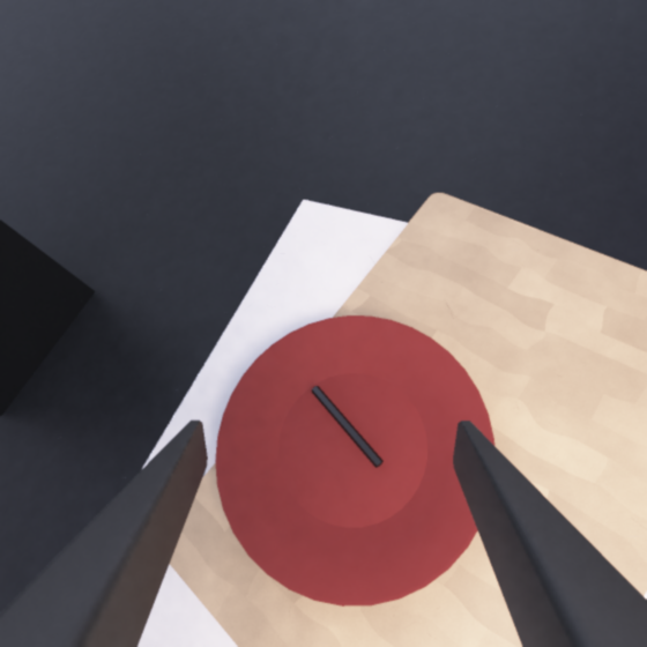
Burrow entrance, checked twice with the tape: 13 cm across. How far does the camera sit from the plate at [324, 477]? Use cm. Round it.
30 cm.

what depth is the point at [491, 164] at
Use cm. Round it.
159 cm.

